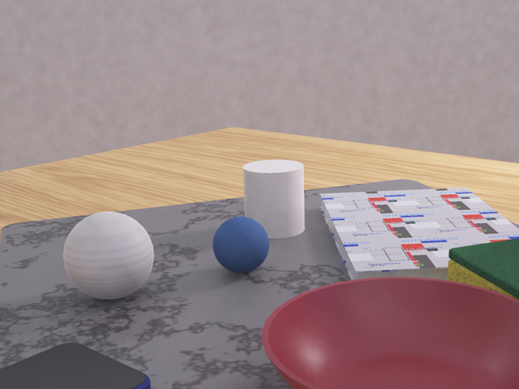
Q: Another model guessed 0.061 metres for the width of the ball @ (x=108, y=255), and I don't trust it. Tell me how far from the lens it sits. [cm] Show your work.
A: True size ≈ 5.5 cm
Edges: (63, 255), (153, 255)
Size in the image = 153 − 63 = 90 px
Focal length ≈ 700 px
Distance from the camera = focal length × true size ÷ size in the image = 700 × 5.5 ÷ 90 = 42.8 cm
